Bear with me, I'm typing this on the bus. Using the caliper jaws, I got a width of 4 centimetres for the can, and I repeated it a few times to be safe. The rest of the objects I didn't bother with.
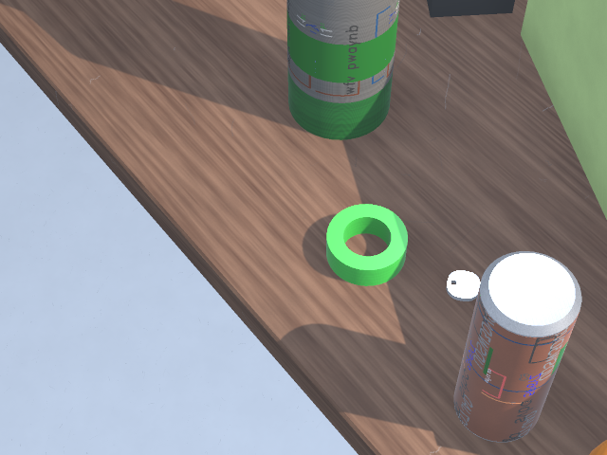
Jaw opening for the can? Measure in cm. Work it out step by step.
Physical size = 4.0 cm (from the question)
There's nothing to calculate: the width is 4.0 cm.
